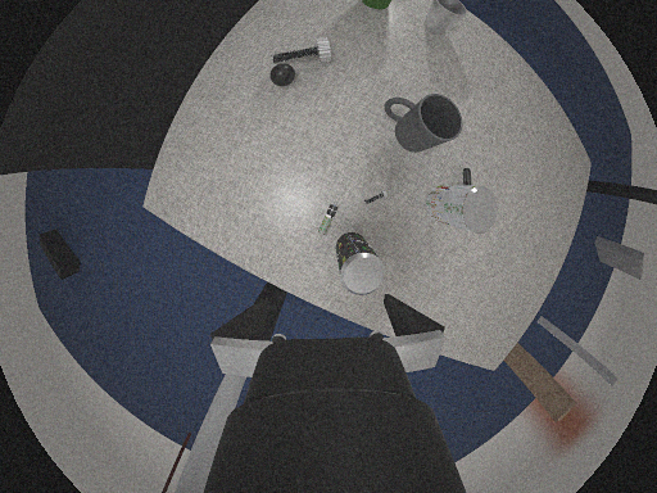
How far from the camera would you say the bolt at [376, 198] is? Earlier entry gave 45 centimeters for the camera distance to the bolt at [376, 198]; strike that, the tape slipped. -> about 34 centimeters
